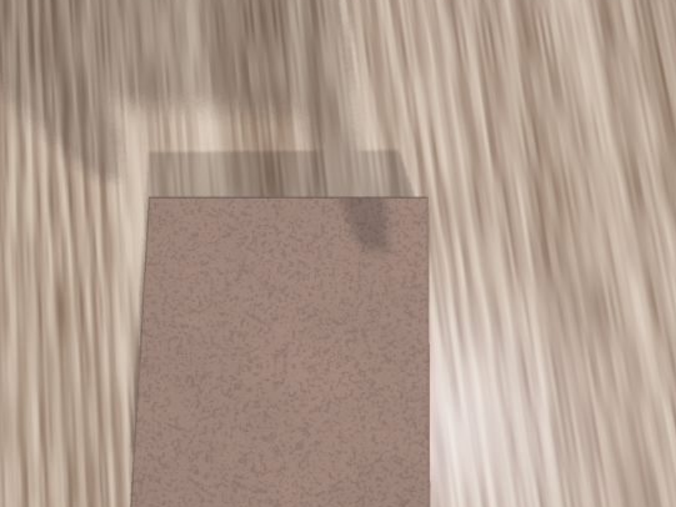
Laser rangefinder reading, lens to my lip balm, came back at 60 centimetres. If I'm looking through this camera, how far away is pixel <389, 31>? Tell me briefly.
Pixel <389, 31> has a depth from the camera of 22 centimetres.
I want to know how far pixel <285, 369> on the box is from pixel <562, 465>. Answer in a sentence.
In the real scene, pixel <285, 369> on the box and pixel <562, 465> are separated by 8 centimetres, point to point.
